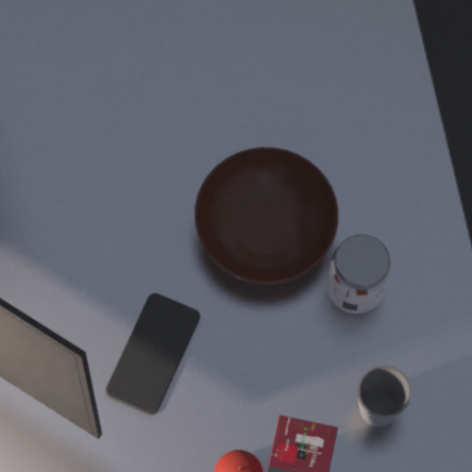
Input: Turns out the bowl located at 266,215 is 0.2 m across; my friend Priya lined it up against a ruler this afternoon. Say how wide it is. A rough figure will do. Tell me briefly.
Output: 0.2 m
